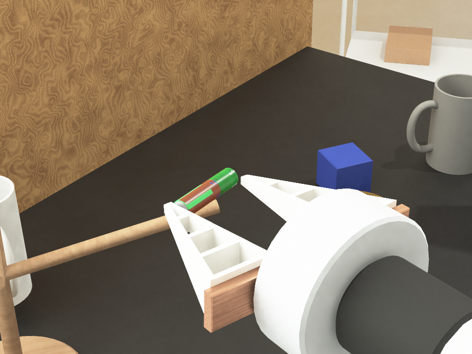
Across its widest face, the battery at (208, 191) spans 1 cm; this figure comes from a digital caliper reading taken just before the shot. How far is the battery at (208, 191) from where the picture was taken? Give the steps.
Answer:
Real span = 1.0 cm (as stated)
Edge pixels: (202, 183), (213, 200)
Span in the image = √((213 − 202)² + (200 − 183)²) = 20 px
Focal length ≈ 900 px
Depth = focal length × real span / span in the image = 900 × 1.0 / 20 = 45.0 cm
